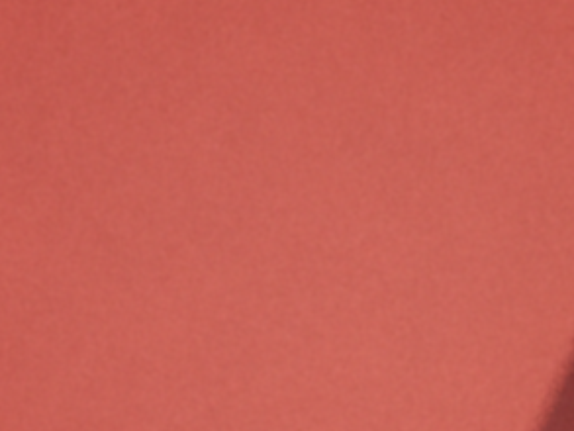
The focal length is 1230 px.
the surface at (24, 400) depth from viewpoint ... 0.31 m
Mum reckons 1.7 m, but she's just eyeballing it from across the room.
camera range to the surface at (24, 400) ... 0.31 m
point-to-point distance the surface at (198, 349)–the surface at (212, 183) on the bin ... 0.04 m
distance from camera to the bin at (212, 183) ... 0.28 m
